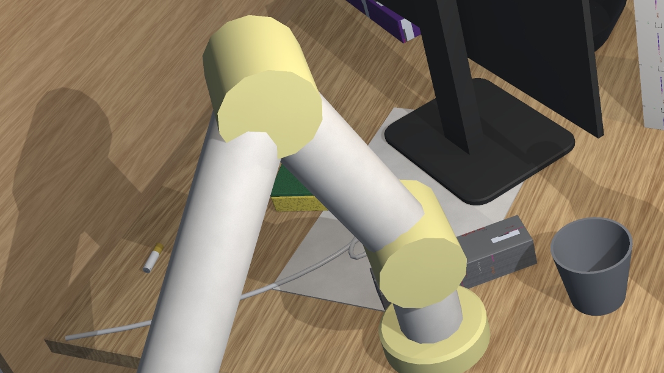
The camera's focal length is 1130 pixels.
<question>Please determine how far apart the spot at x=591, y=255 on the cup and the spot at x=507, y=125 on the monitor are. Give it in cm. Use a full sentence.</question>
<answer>The Euclidean distance from the spot at x=591, y=255 on the cup to the spot at x=507, y=125 on the monitor measures 29 cm.</answer>
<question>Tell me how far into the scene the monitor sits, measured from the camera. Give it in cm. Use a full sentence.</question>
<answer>The distance between the lens and the monitor is 146 cm.</answer>
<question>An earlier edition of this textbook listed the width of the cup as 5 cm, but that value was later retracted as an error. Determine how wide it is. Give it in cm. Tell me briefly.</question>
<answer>The true width of the cup is 8 cm.</answer>
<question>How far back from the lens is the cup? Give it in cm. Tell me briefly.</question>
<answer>The cup sits 122 cm from the camera.</answer>
